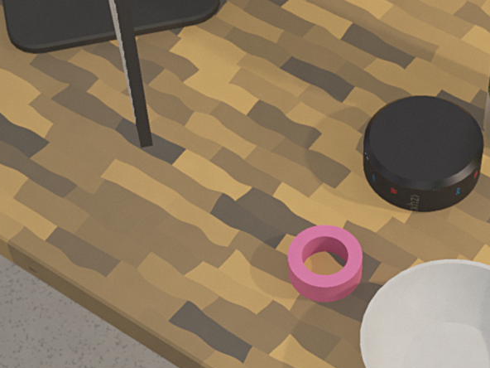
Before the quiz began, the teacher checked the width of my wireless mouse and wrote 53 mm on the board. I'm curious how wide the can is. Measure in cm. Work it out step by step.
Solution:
Distance from the camera: about 100.1 cm
Edges: (364, 151), (482, 156)
Size in the image = sqrt((482 - 364)^2 + (156 - 151)^2) = 118 px
Focal length: about 1420 px
True size = distance from the camera * size in the image / focal length = 100.1 * 118 / 1420 = 8.3 cm
